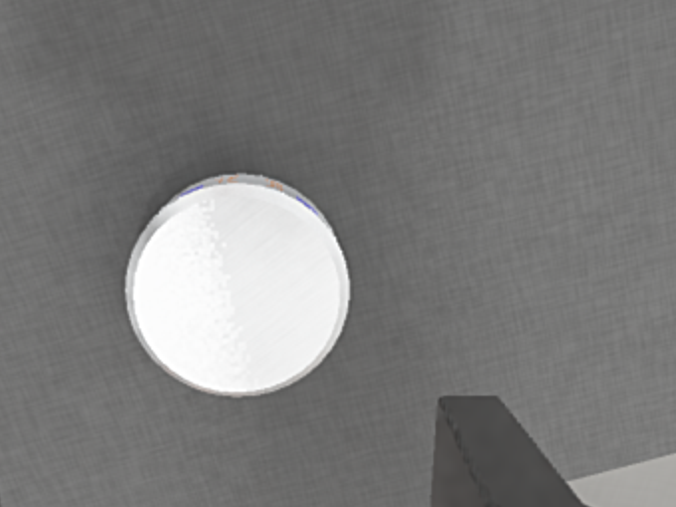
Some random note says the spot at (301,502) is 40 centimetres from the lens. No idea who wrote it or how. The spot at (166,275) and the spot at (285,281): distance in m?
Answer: 0.044 metres.
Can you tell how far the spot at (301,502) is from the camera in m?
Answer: 0.306 metres.
